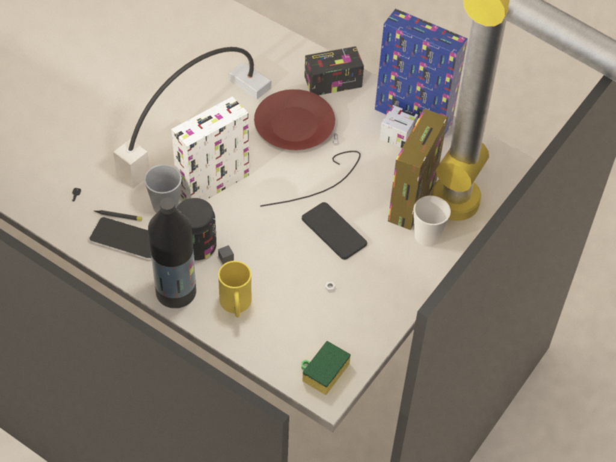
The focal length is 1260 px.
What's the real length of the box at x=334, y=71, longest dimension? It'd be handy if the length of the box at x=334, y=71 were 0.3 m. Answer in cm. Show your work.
Distance ~ 306.6 cm
Edges: (304, 76), (363, 65)
Apparent span = sqrt((363 - 304)**2 + (76 - 65)**2) = 60 px
Physical span = distance * apparent span / focal length = 306.6 * 60 / 1260 = 14.6 cm
